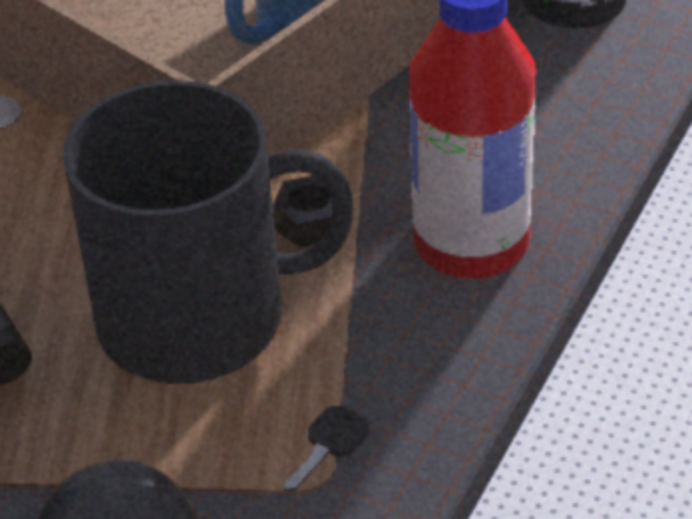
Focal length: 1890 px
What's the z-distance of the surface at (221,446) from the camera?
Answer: The depth is 839 millimeters.
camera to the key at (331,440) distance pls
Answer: Roughly 834 millimeters.
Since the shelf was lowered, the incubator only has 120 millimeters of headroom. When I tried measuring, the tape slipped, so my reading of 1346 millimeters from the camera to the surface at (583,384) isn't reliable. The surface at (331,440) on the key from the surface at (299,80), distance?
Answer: I get 207 millimeters.
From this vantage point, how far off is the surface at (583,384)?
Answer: Its depth is about 2054 millimeters.
